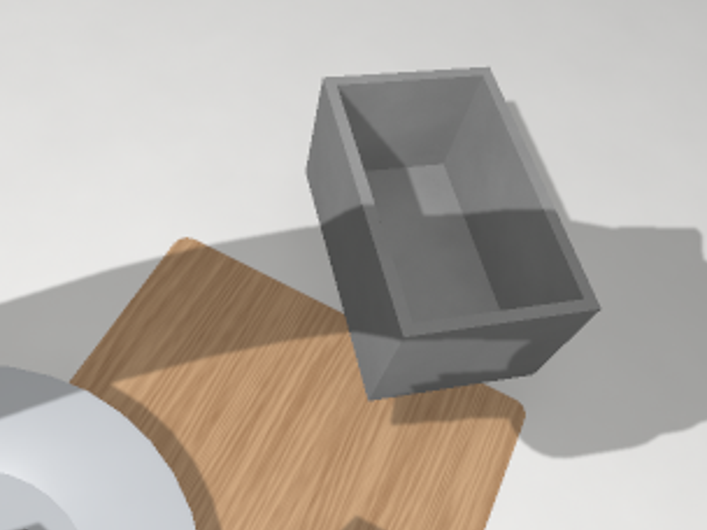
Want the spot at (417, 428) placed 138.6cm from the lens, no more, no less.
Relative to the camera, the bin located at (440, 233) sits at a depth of 44.1cm.
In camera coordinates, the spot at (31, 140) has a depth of 42.7cm.
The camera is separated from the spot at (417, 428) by 36.7cm.
